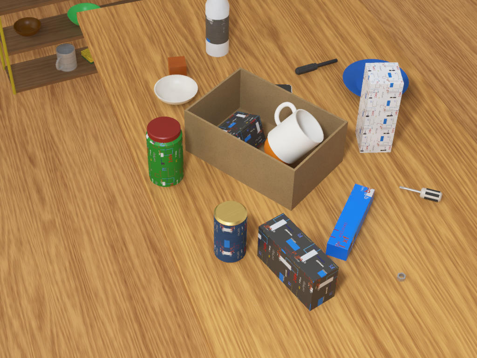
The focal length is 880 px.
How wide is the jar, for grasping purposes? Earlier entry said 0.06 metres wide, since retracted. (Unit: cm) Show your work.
Distance ≈ 186.8 cm
Edge pixels: (147, 152), (182, 151)
Apparent size = √((182 − 147)² + (152 − 151)²) = 35 px
Real size = distance × apparent size ÷ focal length = 186.8 × 35 ÷ 880 = 7.4 cm
